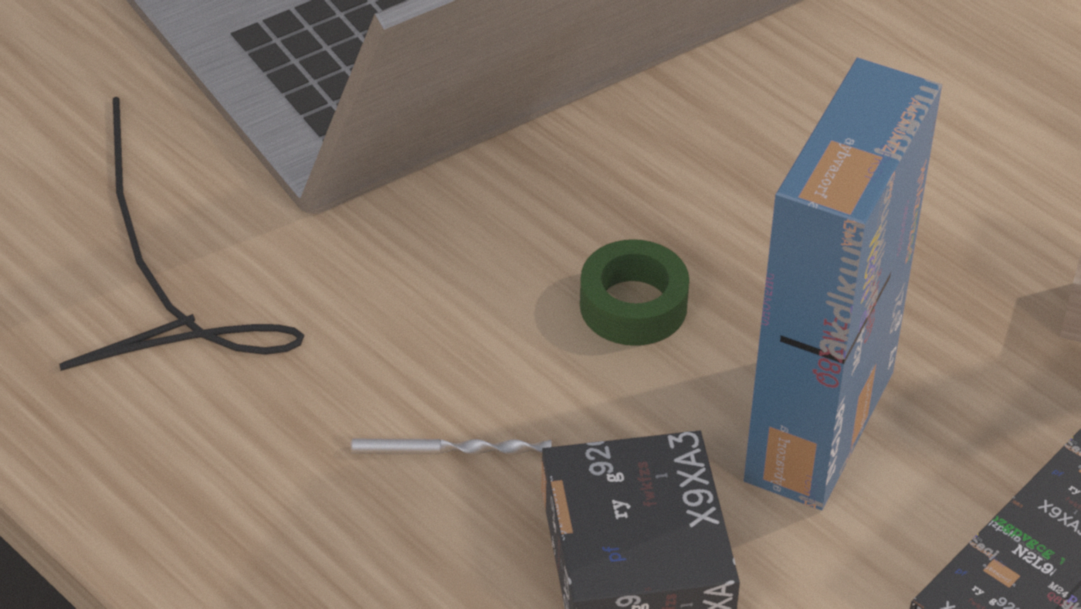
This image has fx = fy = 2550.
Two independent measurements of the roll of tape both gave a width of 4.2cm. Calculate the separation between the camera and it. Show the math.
Actual size = 4.2 cm, as given
Endpoints: (580, 288), (687, 296)
Apparent size = √((687 − 580)² + (296 − 288)²) = 107 px
Distance from the camera = focal length × actual size ÷ apparent size = 2550 × 4.2 ÷ 107 = 100.1 cm
